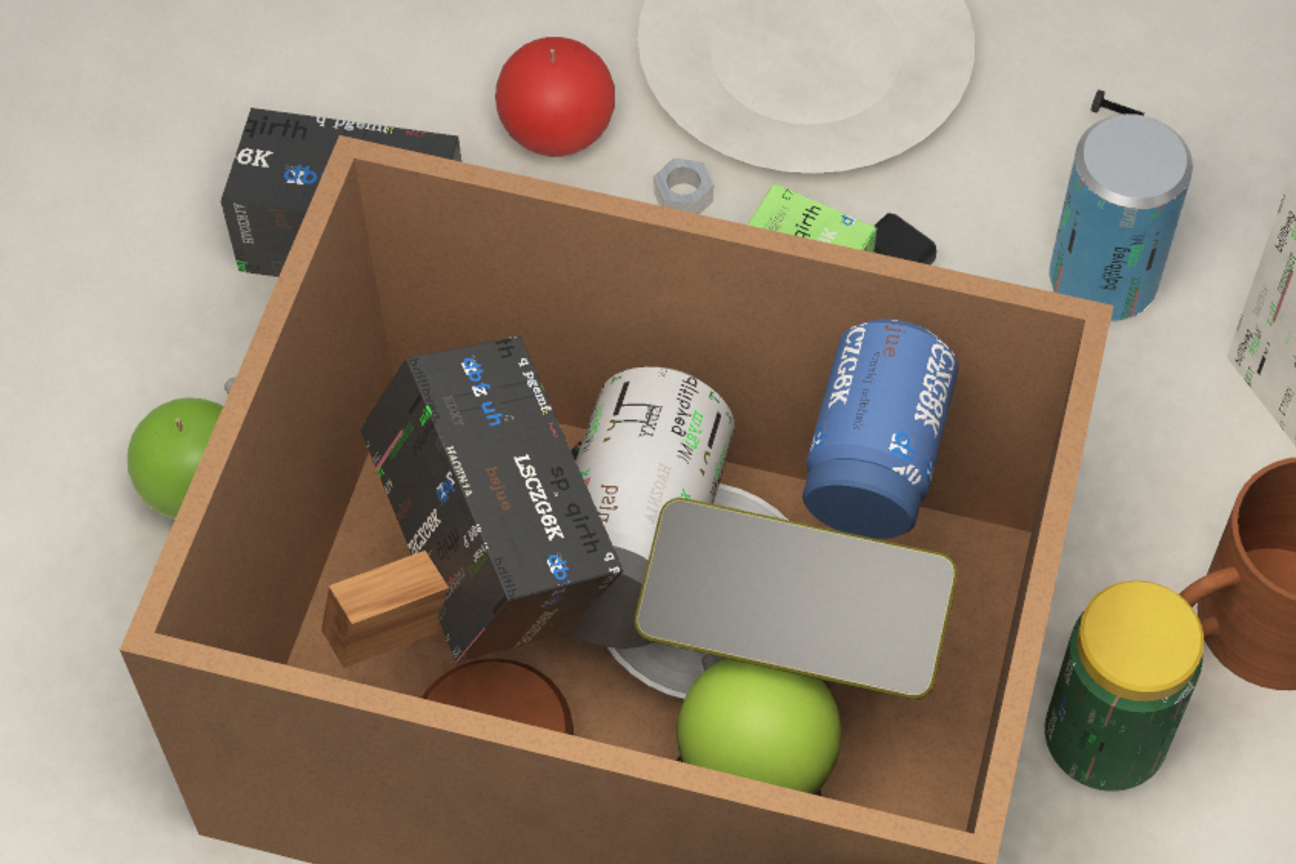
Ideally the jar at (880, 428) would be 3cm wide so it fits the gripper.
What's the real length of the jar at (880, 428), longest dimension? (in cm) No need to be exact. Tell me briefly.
11cm end to end.
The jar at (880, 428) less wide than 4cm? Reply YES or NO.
NO
